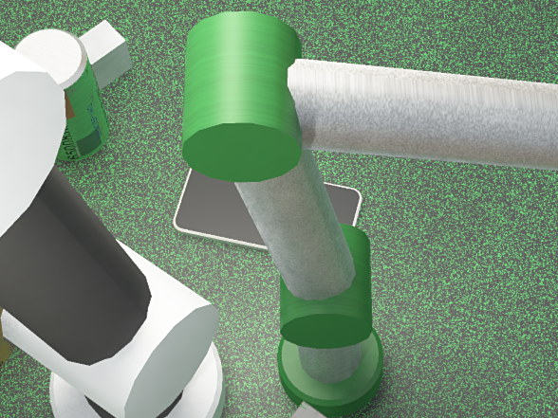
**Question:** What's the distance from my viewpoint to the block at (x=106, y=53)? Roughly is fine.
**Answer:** 1.28m

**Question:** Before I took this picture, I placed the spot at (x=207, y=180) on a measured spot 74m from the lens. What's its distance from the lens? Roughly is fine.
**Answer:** I think there's been a mix-up: it looks like 1.25m, not 74m.

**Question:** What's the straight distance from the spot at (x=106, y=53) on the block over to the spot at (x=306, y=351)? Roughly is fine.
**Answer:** 0.37m

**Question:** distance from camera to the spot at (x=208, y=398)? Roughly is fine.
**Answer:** 1.12m

